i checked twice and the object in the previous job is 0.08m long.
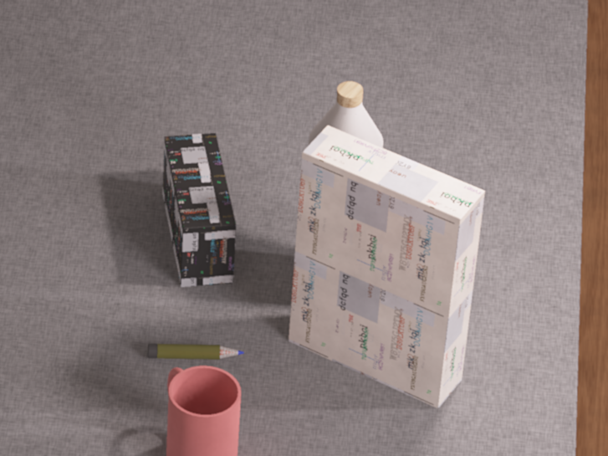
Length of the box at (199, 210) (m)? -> About 0.2m
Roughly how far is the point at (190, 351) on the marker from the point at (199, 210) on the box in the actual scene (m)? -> About 0.18m
